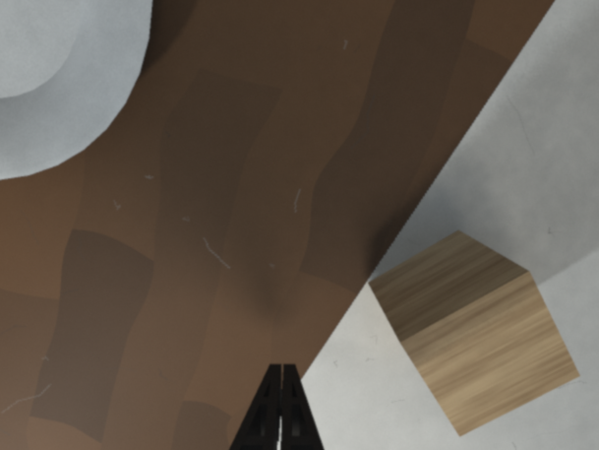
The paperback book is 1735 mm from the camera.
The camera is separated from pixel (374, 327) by 184 mm.
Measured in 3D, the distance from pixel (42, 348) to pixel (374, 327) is 174 mm.
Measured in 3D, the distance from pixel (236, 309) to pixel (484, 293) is 114 mm.
